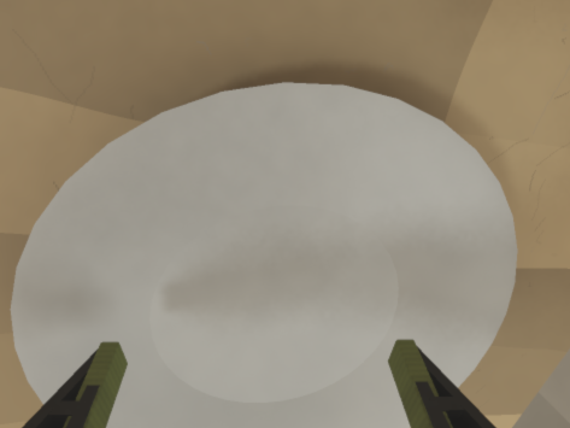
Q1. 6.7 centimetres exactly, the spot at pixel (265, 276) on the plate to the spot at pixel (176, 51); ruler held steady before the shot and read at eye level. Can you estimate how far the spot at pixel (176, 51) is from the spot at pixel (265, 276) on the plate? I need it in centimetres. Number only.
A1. 6.7

